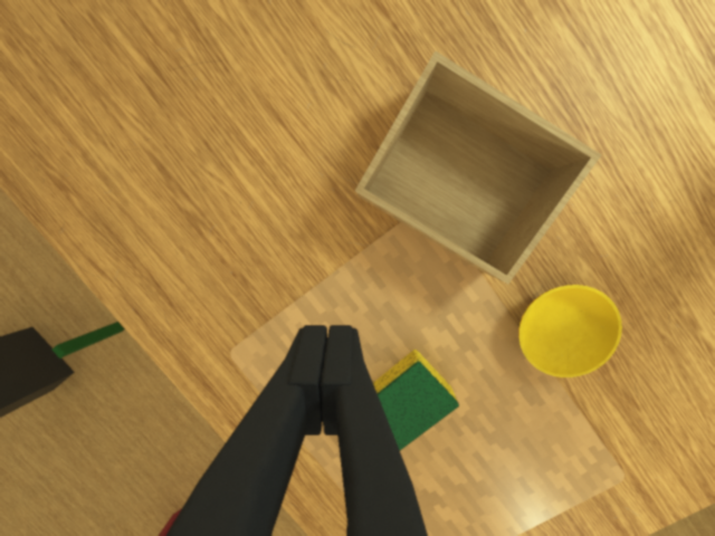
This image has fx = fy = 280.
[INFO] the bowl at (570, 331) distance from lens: 31 cm.
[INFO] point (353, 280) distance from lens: 32 cm.
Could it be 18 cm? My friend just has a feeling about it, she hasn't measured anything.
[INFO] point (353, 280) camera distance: 32 cm.
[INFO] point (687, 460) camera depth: 33 cm.
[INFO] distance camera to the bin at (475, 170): 29 cm.
